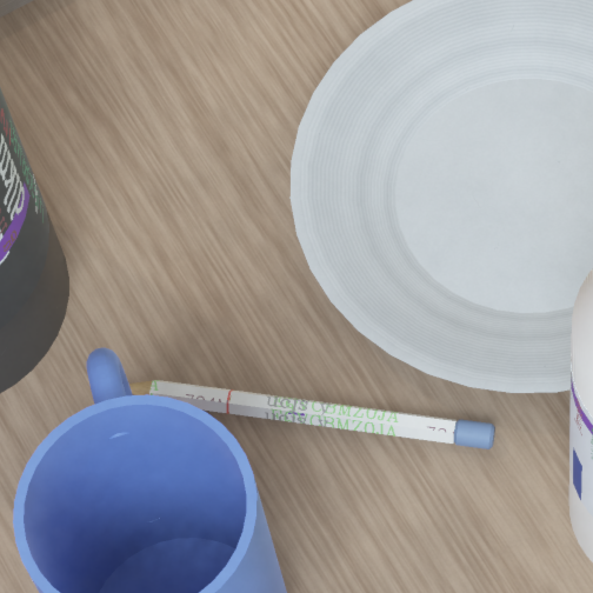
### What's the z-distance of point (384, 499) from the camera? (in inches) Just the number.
32.5

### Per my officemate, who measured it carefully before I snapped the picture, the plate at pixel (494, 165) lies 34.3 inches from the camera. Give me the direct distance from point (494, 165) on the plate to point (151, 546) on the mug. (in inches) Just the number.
7.1

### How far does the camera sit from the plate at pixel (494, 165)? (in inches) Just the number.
34.3

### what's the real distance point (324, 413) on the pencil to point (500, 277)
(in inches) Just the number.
3.1

